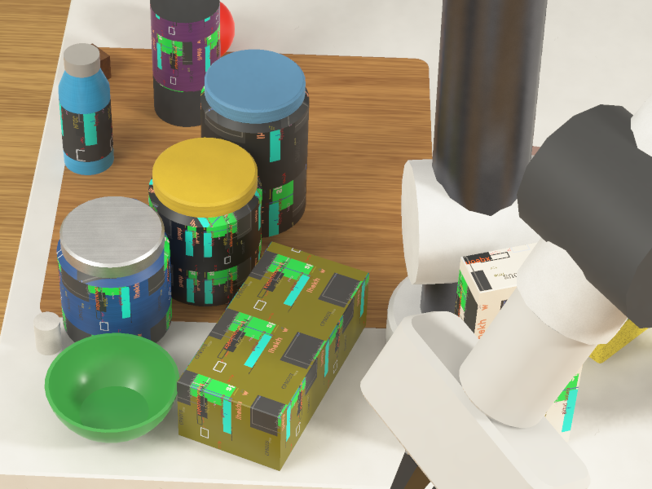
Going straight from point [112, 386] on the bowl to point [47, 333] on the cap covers 0.07 m.
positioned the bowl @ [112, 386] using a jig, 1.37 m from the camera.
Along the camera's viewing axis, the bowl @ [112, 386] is 1.37 m out.
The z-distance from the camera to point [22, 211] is 2.42 m.
